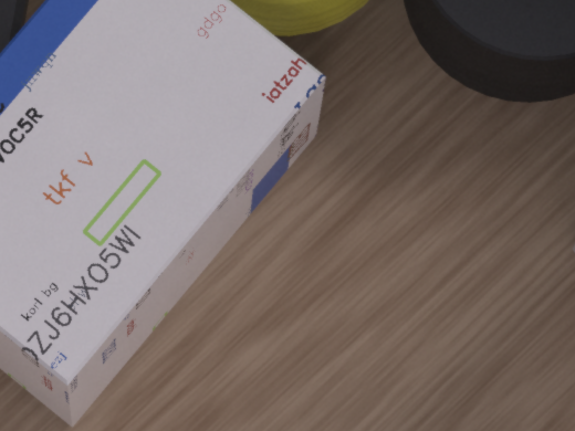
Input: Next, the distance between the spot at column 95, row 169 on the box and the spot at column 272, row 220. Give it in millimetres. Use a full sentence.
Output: As the crow flies, the spot at column 95, row 169 on the box to the spot at column 272, row 220 is 75 millimeters.
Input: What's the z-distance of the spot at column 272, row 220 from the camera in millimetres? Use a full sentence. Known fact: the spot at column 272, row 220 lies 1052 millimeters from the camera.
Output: Relative to the camera, the spot at column 272, row 220 sits at a depth of 1052 millimeters.
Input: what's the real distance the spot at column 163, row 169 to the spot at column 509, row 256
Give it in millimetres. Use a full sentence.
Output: Measured in 3D, the distance from the spot at column 163, row 169 to the spot at column 509, row 256 is 104 millimeters.
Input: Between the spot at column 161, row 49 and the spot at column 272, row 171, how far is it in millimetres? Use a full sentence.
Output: As the crow flies, the spot at column 272, row 171 to the spot at column 161, row 49 is 52 millimeters.
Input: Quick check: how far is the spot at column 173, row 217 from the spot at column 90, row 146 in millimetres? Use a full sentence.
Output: As the crow flies, the spot at column 173, row 217 to the spot at column 90, row 146 is 25 millimeters.
